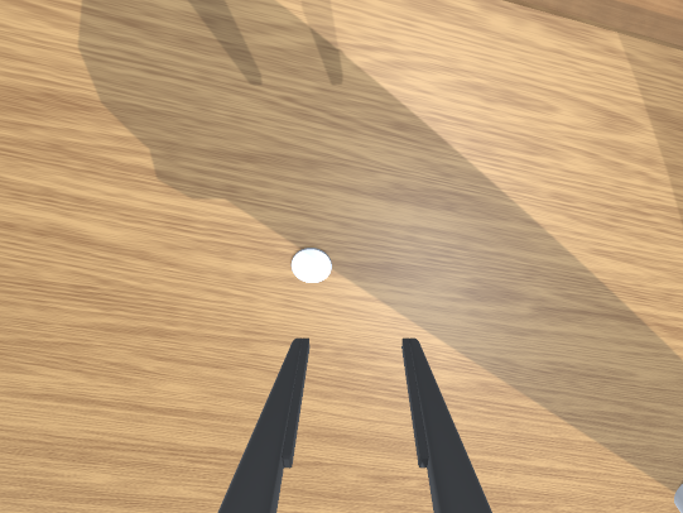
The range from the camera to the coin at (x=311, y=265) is 0.23 m.
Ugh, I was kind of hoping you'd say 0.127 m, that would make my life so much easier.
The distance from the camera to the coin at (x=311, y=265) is 0.23 m.
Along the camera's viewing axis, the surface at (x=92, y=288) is 0.244 m out.
